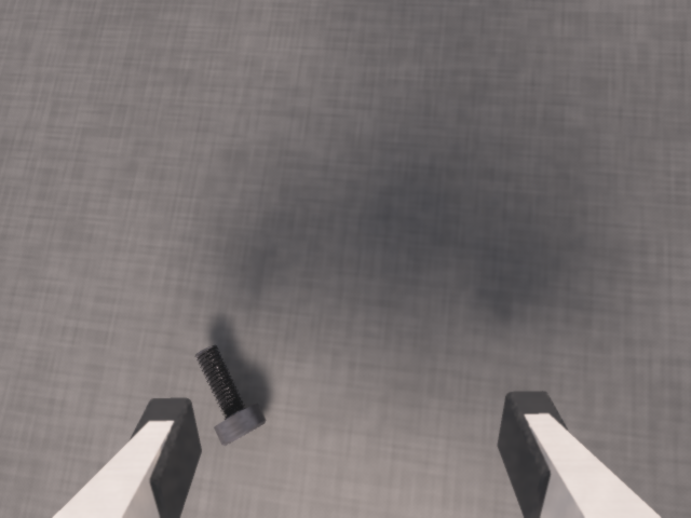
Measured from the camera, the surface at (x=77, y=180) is 0.182 m away.
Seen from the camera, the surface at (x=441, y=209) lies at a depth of 0.165 m.
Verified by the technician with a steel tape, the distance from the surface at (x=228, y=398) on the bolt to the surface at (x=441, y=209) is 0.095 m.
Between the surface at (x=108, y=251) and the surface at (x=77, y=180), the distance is 0.033 m.
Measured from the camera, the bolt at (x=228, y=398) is 0.149 m away.
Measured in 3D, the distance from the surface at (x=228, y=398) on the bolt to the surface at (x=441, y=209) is 0.095 m.
